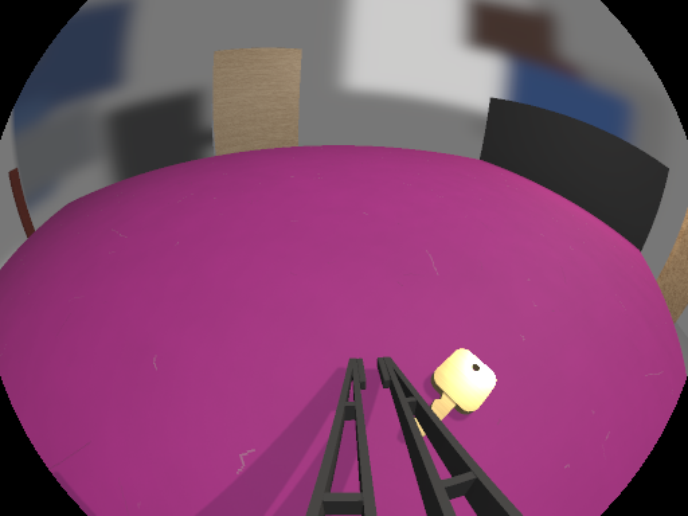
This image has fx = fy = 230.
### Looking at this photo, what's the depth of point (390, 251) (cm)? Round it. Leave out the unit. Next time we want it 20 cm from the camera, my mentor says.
15

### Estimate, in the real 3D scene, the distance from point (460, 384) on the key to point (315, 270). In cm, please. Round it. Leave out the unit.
10

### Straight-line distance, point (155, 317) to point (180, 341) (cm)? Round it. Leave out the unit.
3

